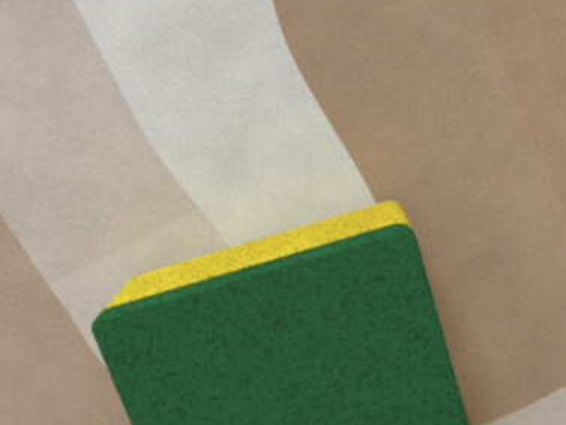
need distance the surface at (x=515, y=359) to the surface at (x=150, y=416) The 3D distance between the surface at (x=515, y=359) and the surface at (x=150, y=416) comes to 0.094 m.
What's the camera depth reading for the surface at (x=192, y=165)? The camera is separated from the surface at (x=192, y=165) by 0.173 m.
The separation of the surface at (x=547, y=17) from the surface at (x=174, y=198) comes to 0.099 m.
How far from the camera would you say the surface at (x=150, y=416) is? The surface at (x=150, y=416) is at a depth of 0.157 m.
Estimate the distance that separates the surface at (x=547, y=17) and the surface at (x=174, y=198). A straight line from the surface at (x=547, y=17) to the surface at (x=174, y=198) would be 0.099 m long.
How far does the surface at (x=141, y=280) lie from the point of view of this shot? The range from the camera to the surface at (x=141, y=280) is 0.172 m.
